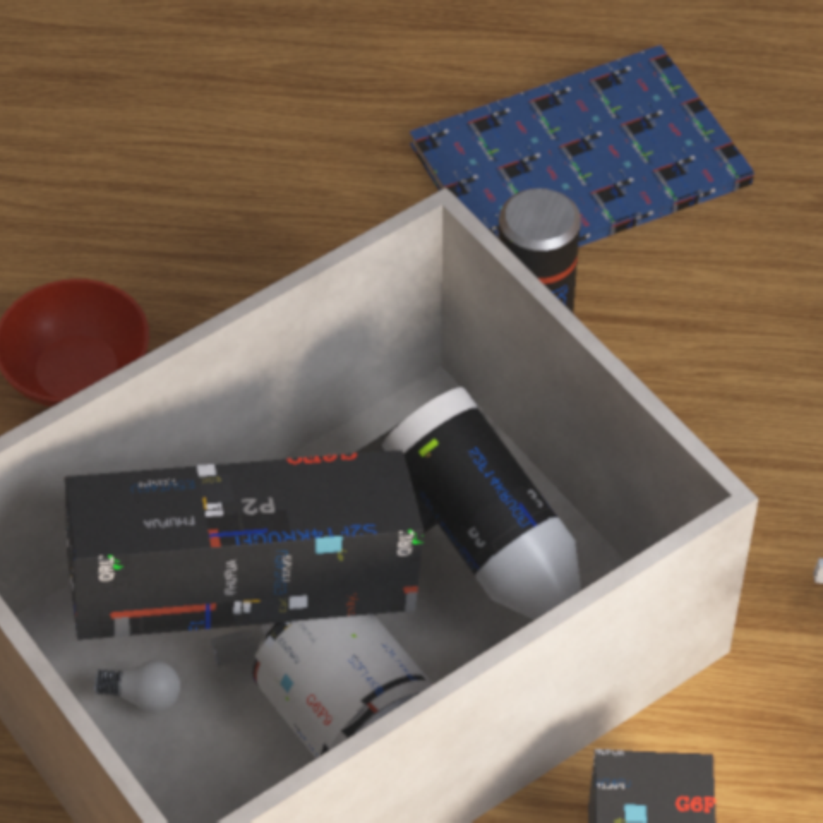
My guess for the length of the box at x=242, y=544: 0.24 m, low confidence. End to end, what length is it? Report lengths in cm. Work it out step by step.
Depth ≈ 142.6 cm
Endpoints: (67, 558), (422, 527)
Size in pixels = √((422 - 67)² + (558 - 527)²) = 356 px
Focal length ≈ 2460 px
Physical size = depth · size in pixels / focal length = 142.6 · 356 / 2460 = 20.6 cm
